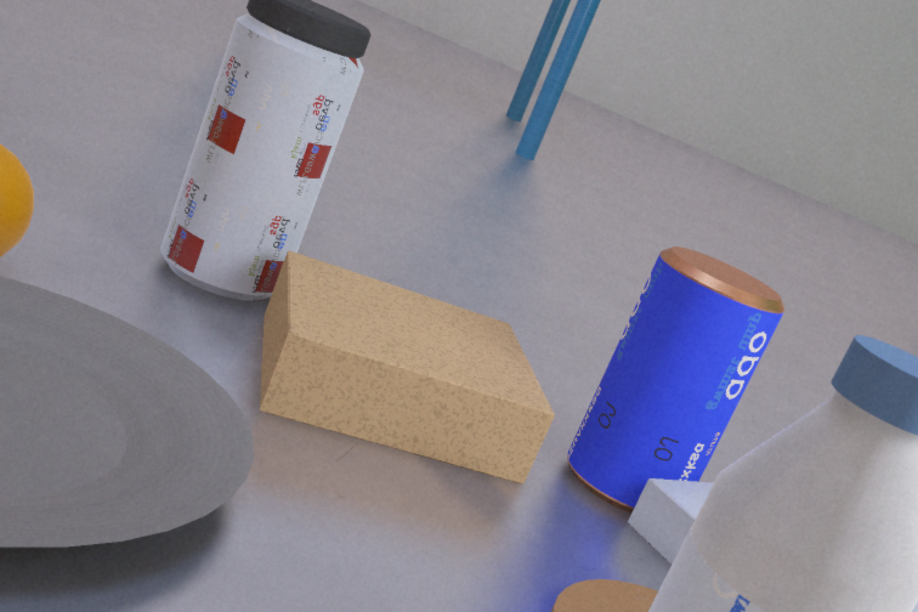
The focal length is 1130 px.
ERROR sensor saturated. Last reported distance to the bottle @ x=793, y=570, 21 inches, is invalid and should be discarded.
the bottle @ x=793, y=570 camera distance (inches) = 11
